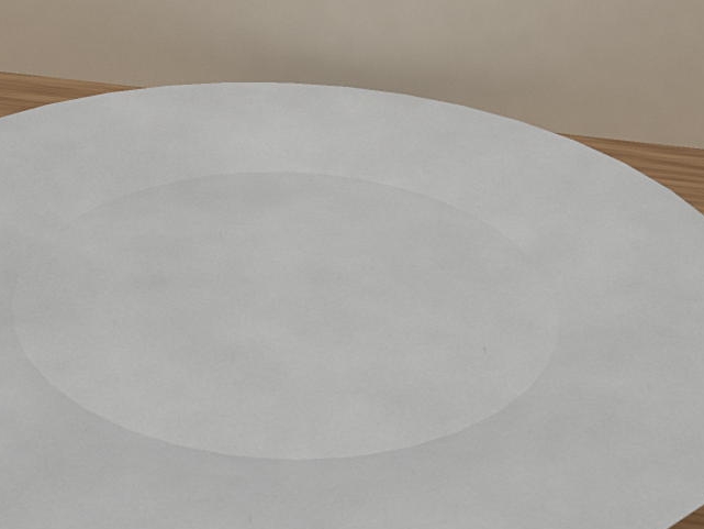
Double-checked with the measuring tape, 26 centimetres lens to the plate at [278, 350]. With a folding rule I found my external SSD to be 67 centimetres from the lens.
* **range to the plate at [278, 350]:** 26 centimetres
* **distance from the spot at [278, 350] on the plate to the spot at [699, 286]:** 11 centimetres
